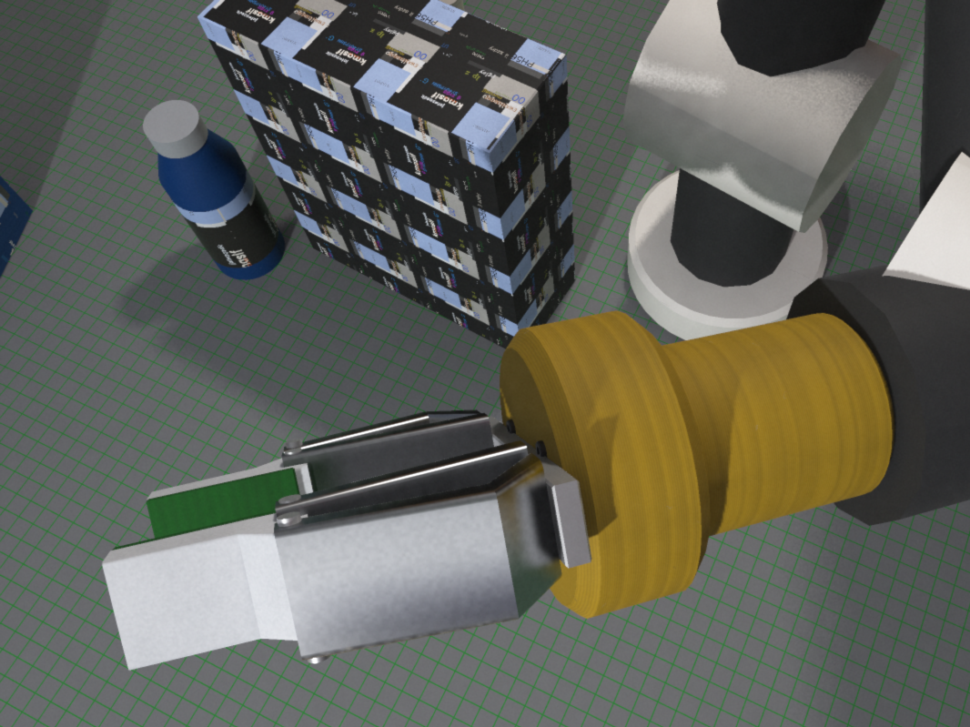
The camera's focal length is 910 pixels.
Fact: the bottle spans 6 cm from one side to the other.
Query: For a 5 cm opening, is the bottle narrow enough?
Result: No.
